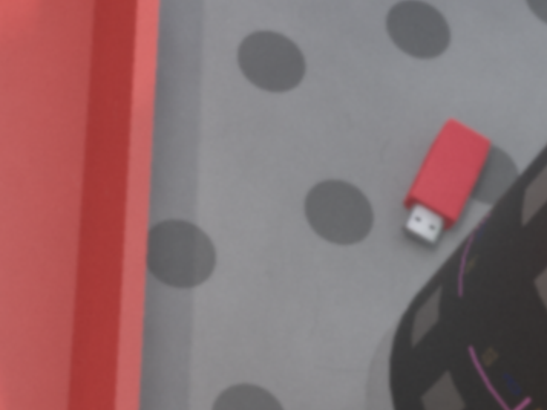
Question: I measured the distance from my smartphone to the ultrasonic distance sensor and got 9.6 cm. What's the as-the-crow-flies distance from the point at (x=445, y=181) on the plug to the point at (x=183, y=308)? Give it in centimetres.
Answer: Approximately 6.9 cm.

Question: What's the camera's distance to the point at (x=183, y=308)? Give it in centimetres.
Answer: It's roughly 45.8 cm from the lens.

